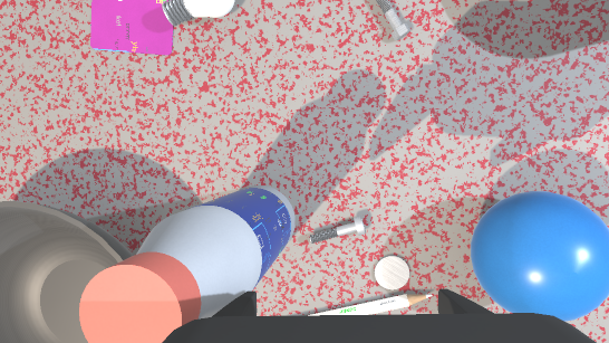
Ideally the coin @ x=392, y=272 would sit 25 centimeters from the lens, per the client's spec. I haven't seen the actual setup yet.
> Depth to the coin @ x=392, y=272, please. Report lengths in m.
0.238
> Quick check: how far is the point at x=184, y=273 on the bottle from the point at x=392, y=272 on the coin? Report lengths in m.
0.155
